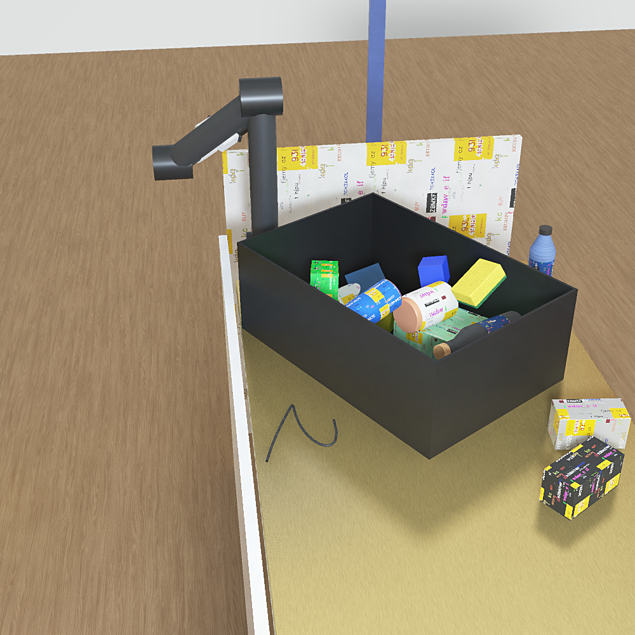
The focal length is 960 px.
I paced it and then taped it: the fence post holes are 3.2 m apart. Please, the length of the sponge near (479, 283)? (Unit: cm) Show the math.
Distance ≈ 196.5 cm
Edge pixels: (460, 302), (497, 263)
Span in pixels = sqrt((497 - 460)^2 + (302 - 263)^2) = 54 px
Actual span = distance * span in pixels / focal length = 196.5 * 54 / 960 = 11.1 cm
